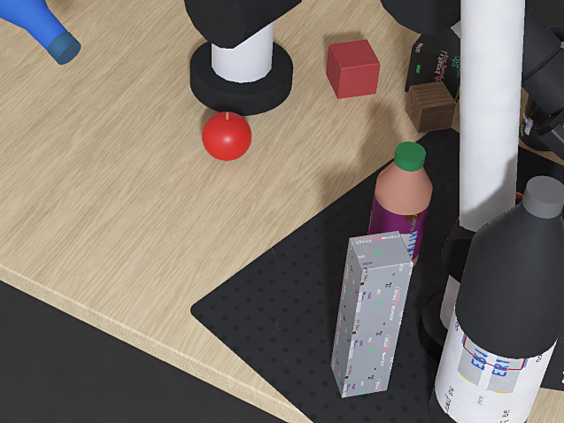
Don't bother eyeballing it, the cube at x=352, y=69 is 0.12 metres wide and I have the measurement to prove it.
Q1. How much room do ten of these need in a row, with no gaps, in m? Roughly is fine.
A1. 1.2 metres

